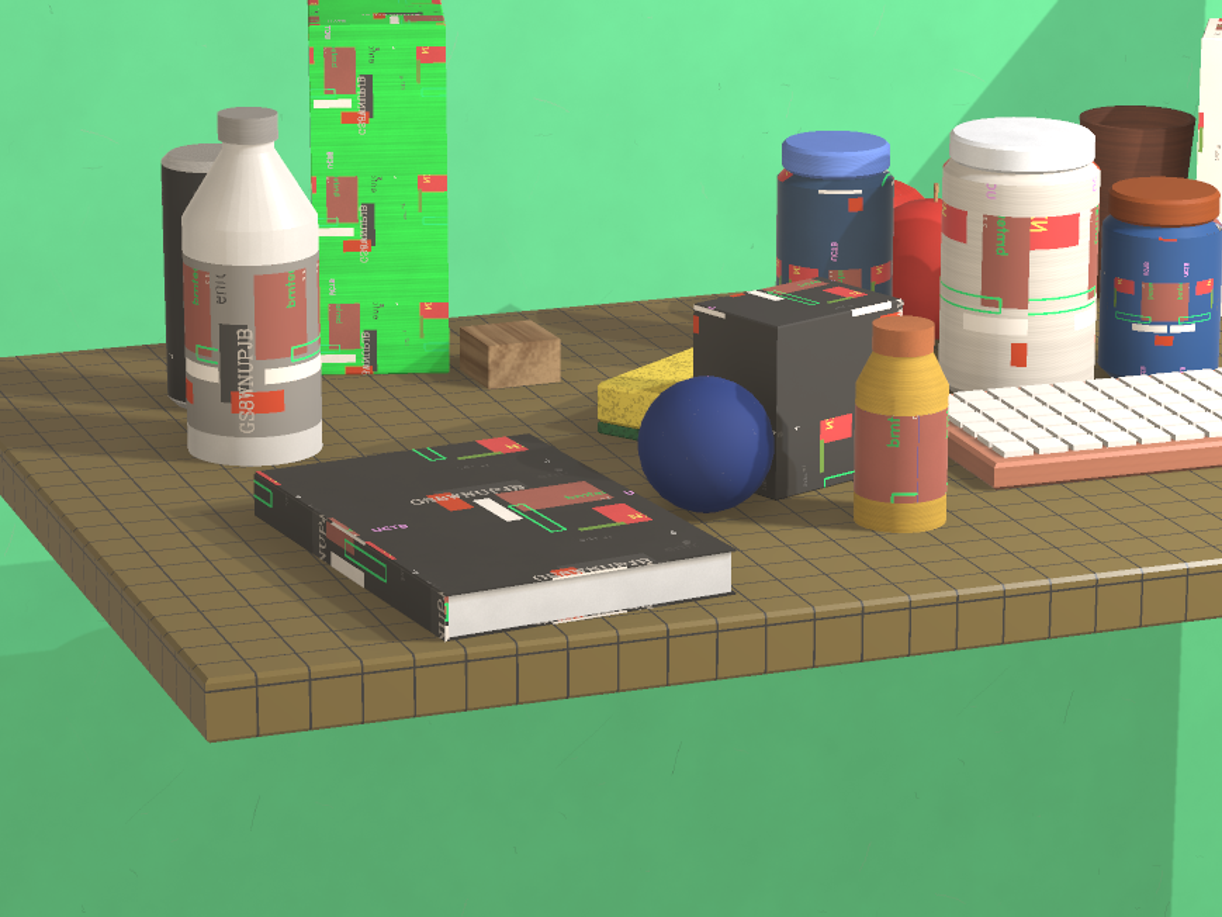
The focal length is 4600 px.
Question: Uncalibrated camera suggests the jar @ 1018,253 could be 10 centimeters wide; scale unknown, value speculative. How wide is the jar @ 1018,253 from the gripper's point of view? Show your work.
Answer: Depth ~ 244.1 cm
Opposite edges: (940, 253), (1096, 257)
Size in the image = sqrt((1096 - 940)**2 + (257 - 253)**2) = 156 px
Physical size = depth * size in the image / focal length = 244.1 * 156 / 4600 = 8.3 cm
